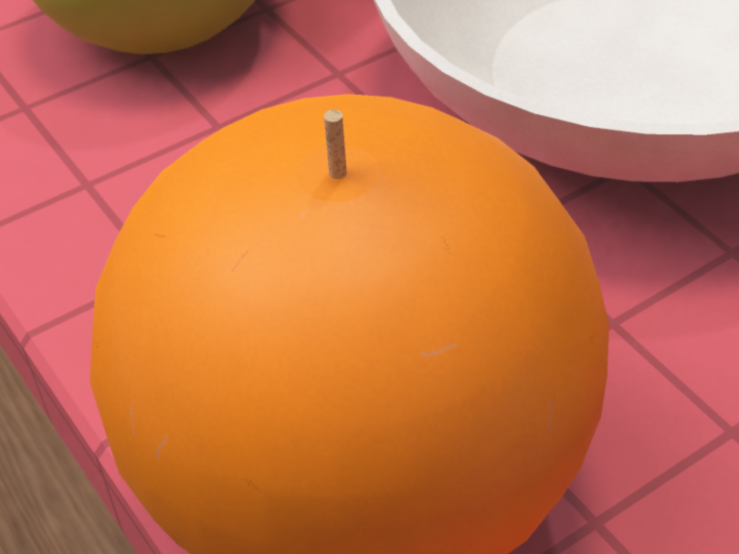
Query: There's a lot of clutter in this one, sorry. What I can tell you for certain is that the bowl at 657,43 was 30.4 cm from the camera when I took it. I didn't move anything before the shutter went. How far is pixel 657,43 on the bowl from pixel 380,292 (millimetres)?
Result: ~167 mm
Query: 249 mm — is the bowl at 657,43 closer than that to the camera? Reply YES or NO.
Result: NO
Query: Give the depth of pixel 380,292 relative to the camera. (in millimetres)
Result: ~163 mm
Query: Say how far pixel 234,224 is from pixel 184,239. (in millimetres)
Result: ~8 mm
